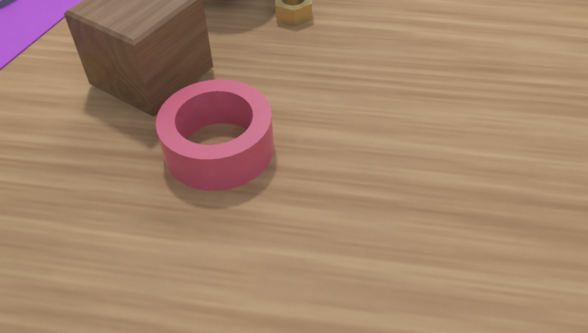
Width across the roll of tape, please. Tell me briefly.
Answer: Maybe 4.5 centimetres.
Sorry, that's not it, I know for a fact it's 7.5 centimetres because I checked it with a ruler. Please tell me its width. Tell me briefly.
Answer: Using the given value, 7.5 centimetres.
